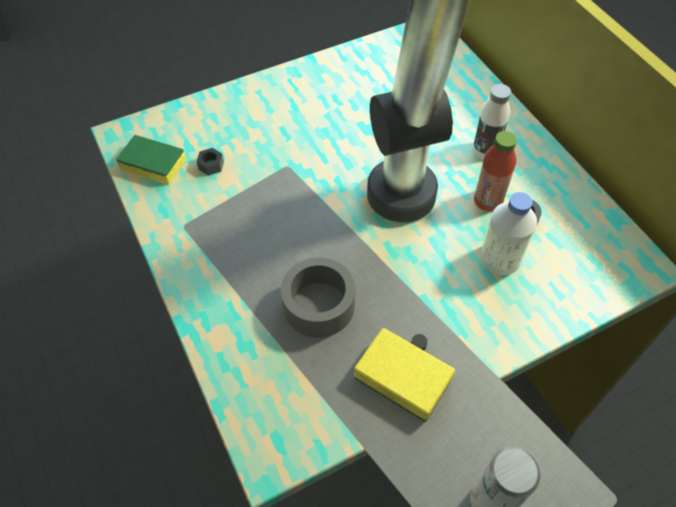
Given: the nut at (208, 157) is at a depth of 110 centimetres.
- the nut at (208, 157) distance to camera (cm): 110
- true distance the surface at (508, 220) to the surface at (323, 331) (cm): 29.4
